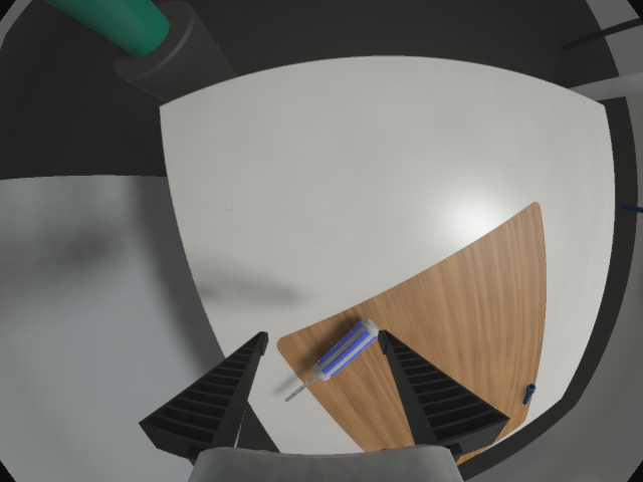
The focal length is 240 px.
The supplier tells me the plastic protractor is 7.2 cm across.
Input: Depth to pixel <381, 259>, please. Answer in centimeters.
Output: 19.2 cm
